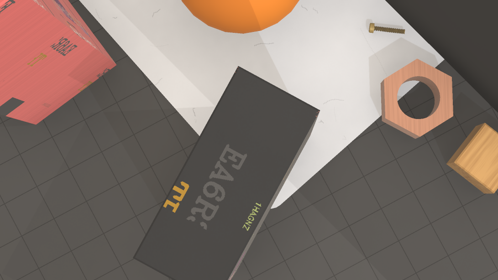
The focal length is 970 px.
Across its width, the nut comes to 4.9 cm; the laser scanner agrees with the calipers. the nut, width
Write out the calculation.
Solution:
True size ≈ 4.9 cm, as given
No estimate is needed, so the answer is 4.9 cm.
